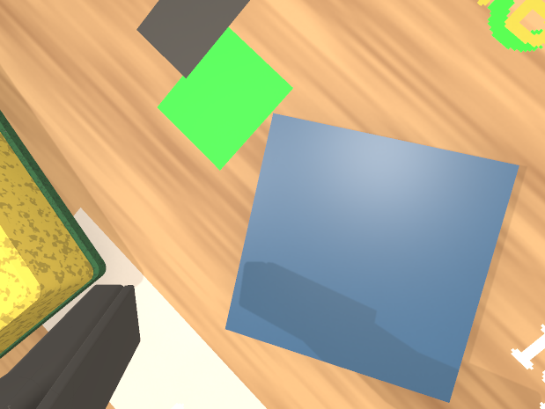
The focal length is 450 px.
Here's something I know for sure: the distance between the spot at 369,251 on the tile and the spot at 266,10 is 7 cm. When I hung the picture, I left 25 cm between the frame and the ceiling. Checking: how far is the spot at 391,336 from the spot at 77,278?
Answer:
The segment joining the spot at 391,336 and the spot at 77,278 has a length of 9 cm.
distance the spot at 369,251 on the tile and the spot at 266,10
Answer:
The Euclidean distance from the spot at 369,251 on the tile to the spot at 266,10 measures 7 cm.
